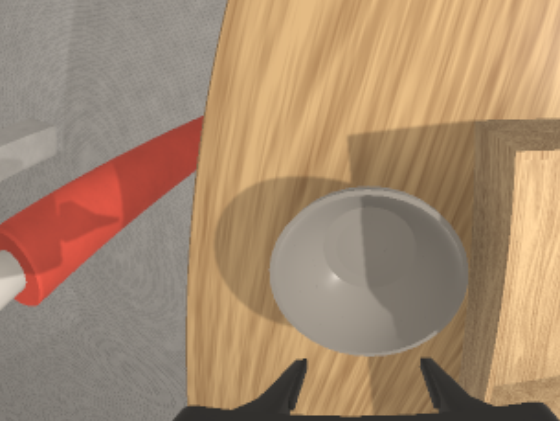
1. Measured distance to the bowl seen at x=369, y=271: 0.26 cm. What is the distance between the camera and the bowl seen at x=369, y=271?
Roughly 0.26 meters. The 0.26 cm figure must have the wrong number or unit.
